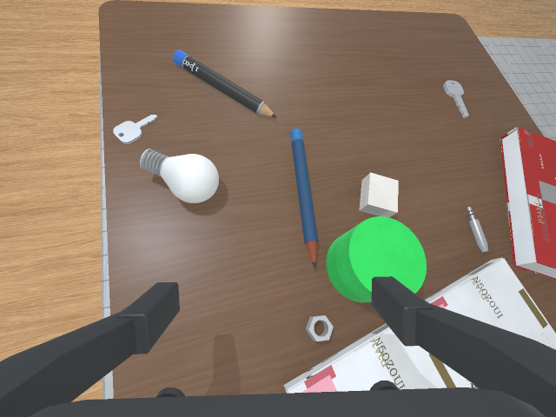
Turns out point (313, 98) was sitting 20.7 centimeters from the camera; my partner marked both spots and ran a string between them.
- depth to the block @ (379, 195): 17.1 centimeters
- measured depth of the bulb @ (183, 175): 13.5 centimeters
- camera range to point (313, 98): 20.7 centimeters
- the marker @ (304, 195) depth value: 16.5 centimeters
